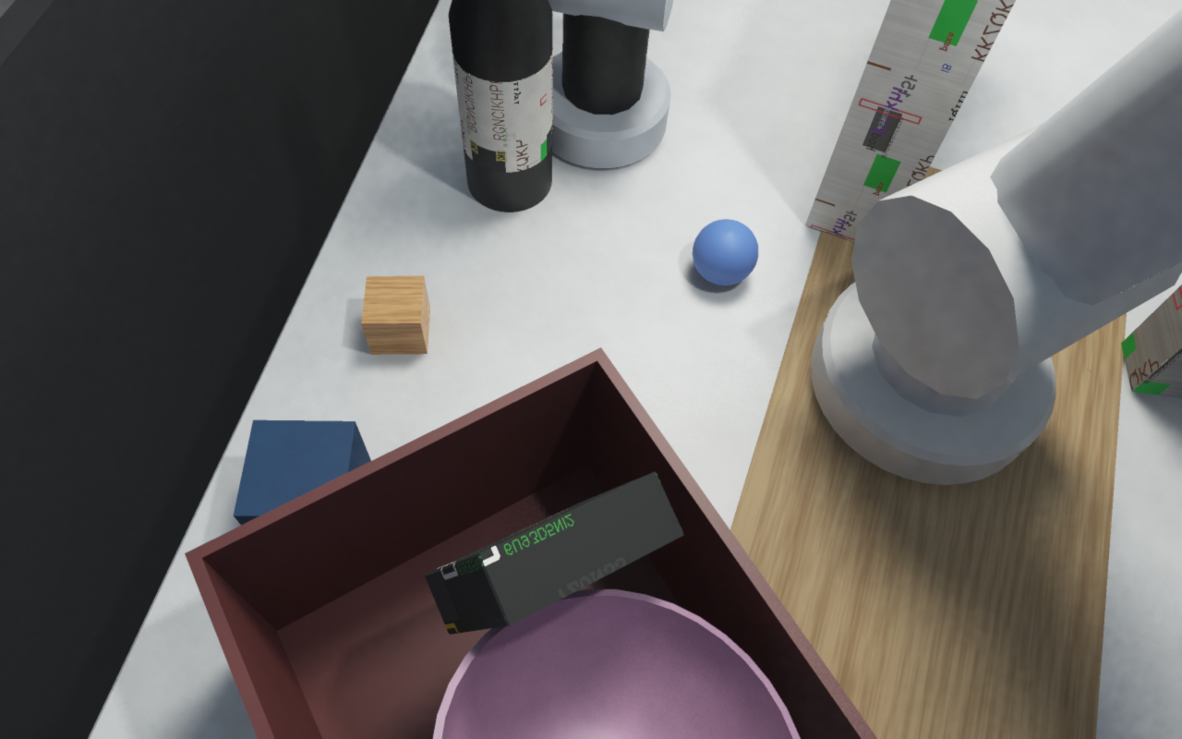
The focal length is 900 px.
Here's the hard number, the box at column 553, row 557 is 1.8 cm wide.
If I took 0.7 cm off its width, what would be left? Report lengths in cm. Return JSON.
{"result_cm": 1.1}
